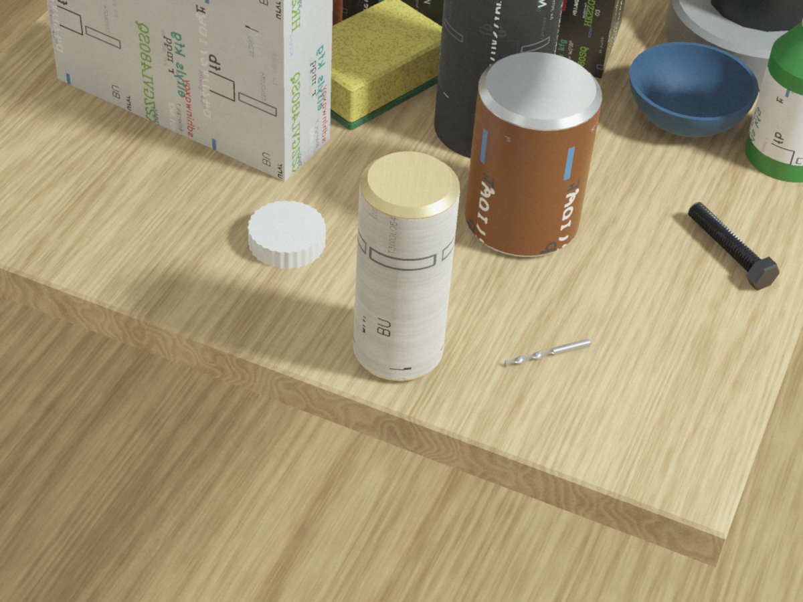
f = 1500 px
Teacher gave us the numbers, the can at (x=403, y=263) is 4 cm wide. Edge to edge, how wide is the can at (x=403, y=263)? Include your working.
True span = 4.0 cm, as given
So the width is 4.0 cm.
